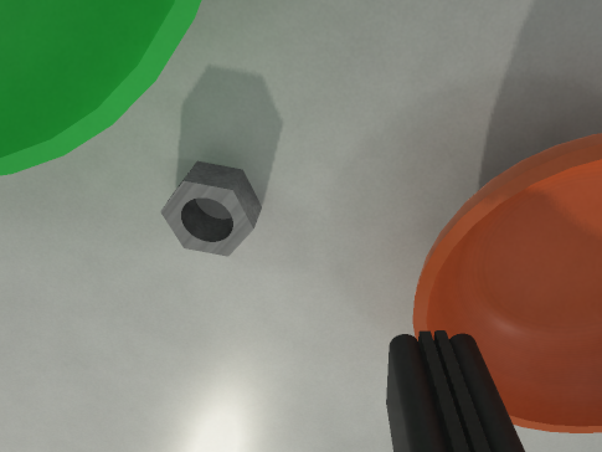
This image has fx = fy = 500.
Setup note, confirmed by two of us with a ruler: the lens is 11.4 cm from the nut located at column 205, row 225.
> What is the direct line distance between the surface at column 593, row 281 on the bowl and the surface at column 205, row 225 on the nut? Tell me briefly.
8.9 cm
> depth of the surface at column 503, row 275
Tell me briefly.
Depth: 11.1 cm.
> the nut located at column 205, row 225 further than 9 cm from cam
yes
